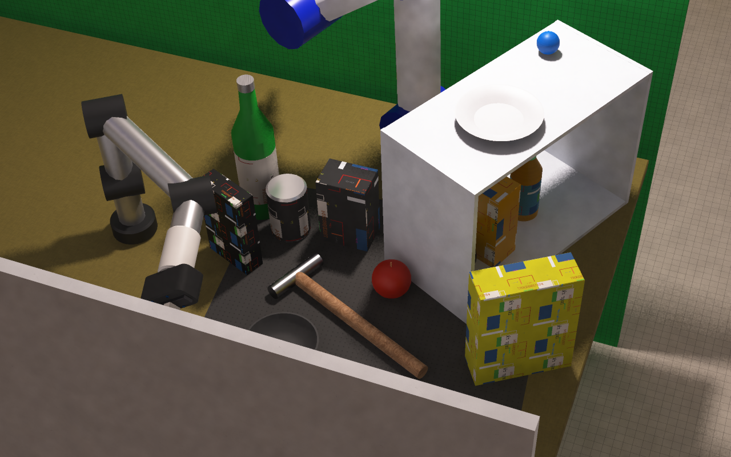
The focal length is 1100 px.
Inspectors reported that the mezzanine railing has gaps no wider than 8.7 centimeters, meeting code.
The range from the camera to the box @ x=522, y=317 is 168 centimeters.
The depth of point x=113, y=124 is 183 centimeters.
